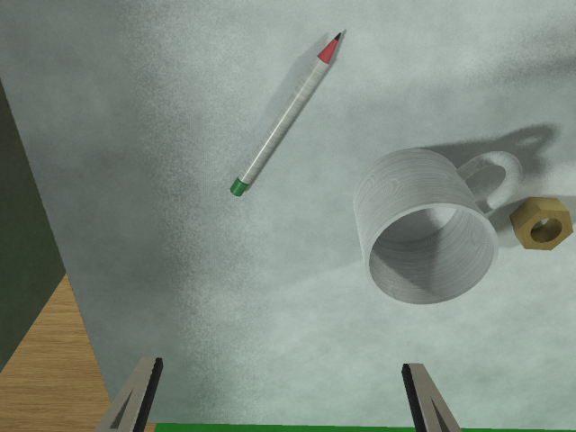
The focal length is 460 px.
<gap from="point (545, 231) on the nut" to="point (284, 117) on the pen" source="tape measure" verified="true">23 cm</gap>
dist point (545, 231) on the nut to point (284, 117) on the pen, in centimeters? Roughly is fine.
23 cm

